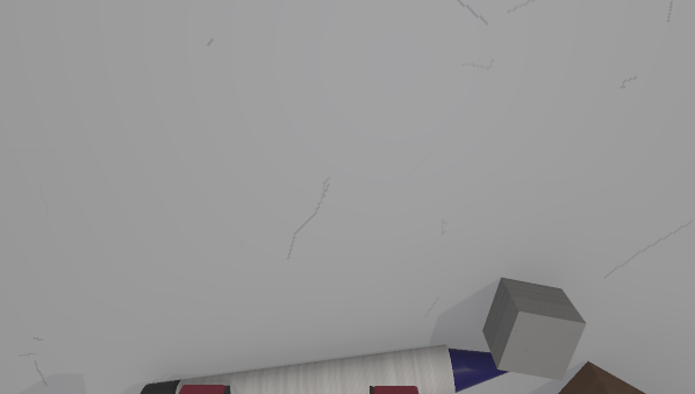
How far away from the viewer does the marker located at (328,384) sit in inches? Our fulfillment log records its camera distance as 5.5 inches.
5.5 inches.
